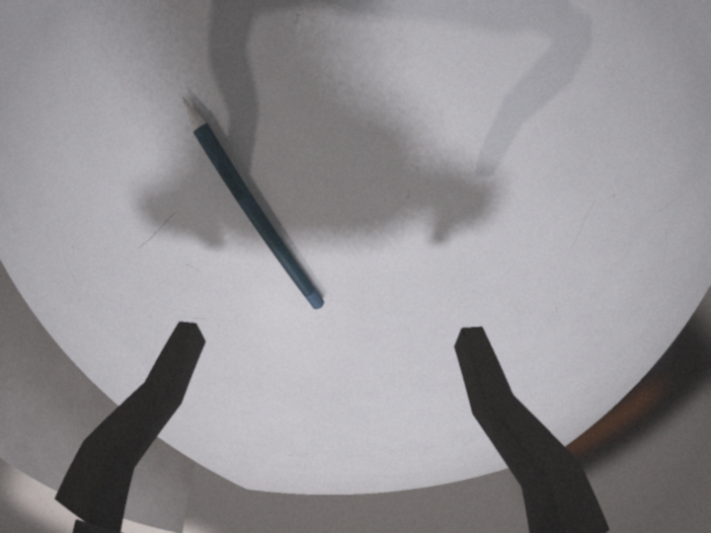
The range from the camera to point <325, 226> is 5 in.
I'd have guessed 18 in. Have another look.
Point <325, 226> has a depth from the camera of 5 in.
